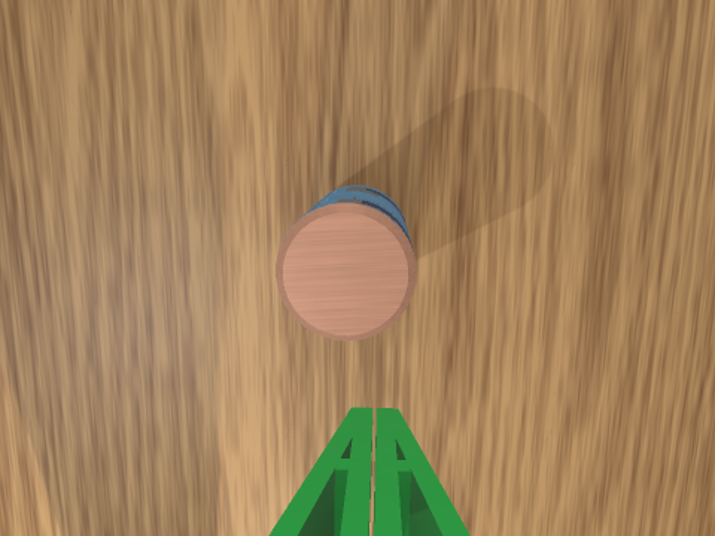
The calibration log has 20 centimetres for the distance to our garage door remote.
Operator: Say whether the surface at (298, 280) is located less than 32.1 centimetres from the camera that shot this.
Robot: Yes
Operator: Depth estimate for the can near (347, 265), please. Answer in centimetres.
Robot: It's roughly 27.6 centimetres from the lens.
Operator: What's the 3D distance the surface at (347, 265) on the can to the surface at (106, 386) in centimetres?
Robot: Estimated: 24.2 centimetres.
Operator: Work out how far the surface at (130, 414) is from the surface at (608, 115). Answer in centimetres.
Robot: About 38 centimetres apart.
